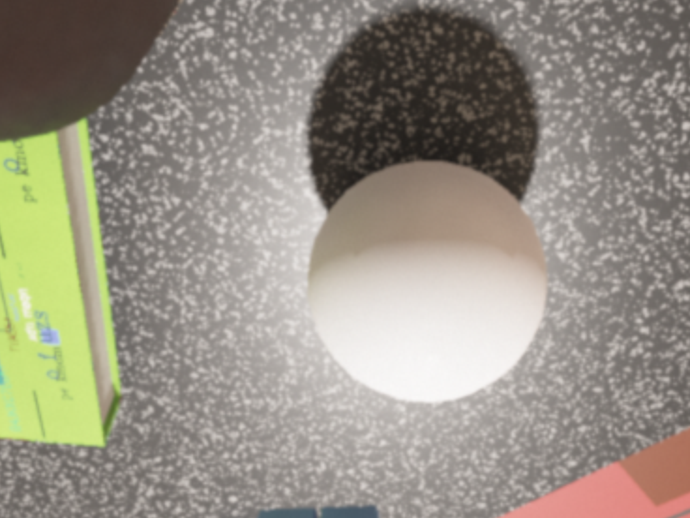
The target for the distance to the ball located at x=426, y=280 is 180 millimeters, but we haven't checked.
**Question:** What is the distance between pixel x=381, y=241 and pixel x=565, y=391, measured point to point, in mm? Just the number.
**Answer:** 112

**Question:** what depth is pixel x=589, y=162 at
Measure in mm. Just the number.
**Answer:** 200

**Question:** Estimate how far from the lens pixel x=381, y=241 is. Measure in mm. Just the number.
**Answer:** 163

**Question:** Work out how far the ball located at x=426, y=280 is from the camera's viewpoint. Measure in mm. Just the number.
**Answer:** 159

